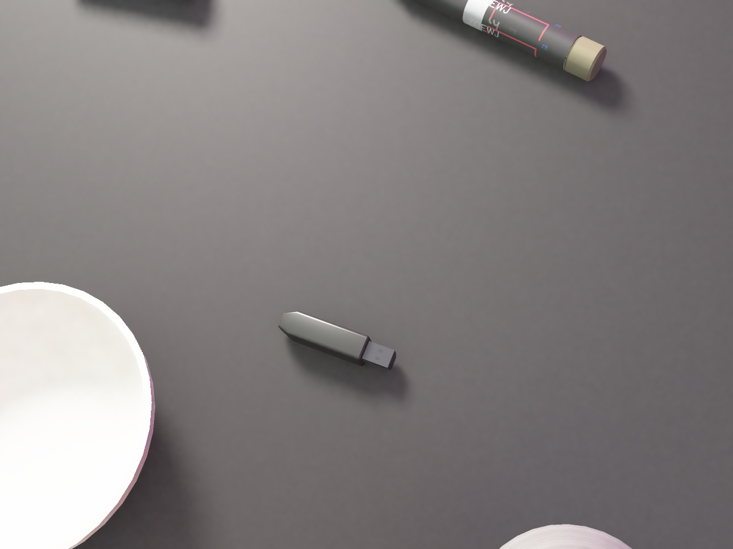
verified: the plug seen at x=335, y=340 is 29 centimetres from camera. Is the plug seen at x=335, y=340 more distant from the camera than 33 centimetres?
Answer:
No
